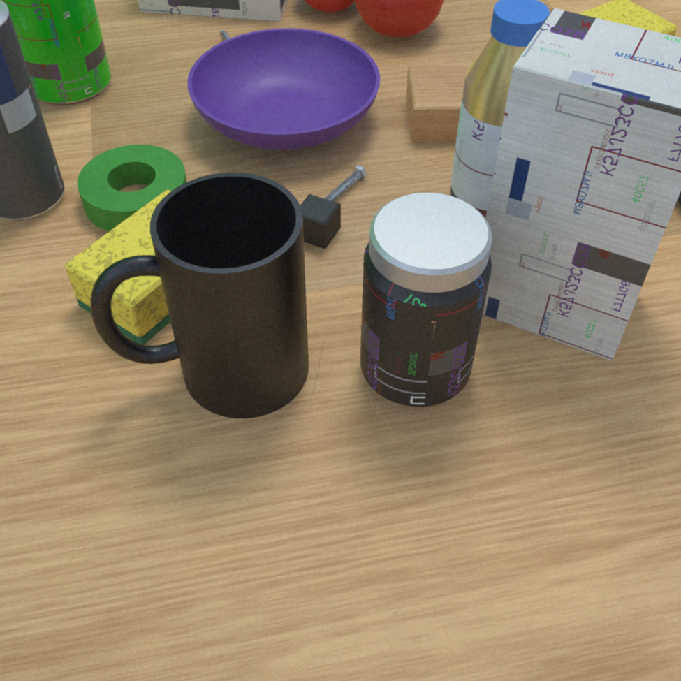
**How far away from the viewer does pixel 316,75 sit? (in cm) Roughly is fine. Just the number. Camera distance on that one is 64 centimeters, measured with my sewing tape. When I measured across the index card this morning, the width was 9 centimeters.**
64

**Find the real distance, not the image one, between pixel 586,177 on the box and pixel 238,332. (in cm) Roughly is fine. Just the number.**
18

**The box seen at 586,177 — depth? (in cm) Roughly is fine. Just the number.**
39

